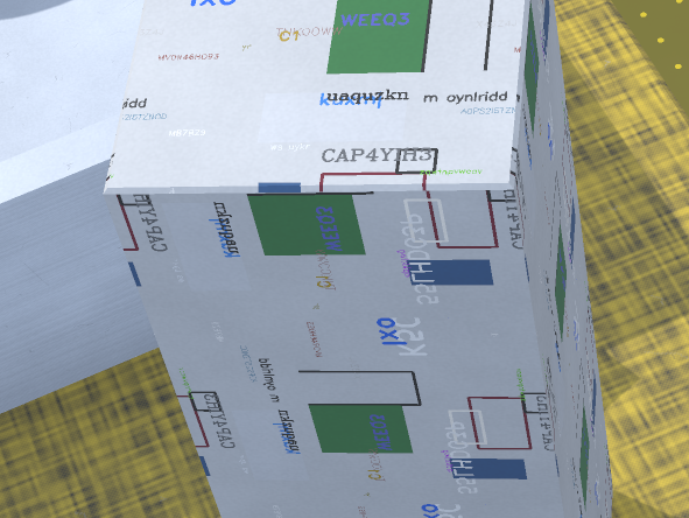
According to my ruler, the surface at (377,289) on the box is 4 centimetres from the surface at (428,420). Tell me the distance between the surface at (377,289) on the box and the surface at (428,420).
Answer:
4 centimetres.
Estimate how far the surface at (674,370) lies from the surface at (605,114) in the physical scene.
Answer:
About 8.6 centimetres.
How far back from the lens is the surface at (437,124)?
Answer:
About 39.2 centimetres.
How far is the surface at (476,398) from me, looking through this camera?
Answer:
About 43.1 centimetres.
